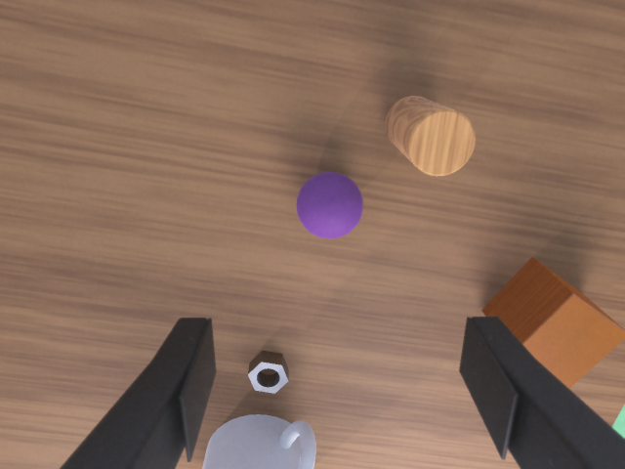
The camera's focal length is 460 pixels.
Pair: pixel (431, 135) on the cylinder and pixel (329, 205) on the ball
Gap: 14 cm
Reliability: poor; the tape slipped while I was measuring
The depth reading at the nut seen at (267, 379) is 33.9 cm.
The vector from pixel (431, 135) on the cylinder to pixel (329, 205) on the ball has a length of 6.7 cm.
